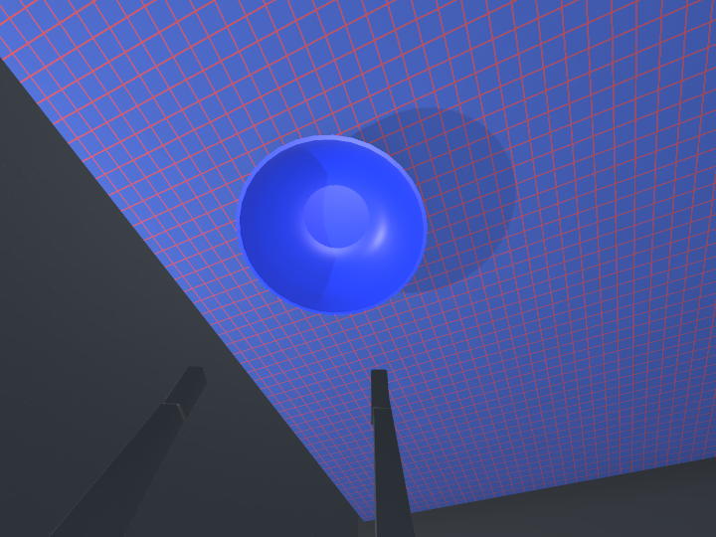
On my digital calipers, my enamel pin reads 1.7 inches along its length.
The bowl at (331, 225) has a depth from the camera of 11.8 inches.
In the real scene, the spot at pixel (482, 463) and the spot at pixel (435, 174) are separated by 18.2 inches, point to point.
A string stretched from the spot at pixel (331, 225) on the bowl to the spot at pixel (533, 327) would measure 10.4 inches.
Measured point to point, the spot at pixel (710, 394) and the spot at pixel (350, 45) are 23.8 inches apart.
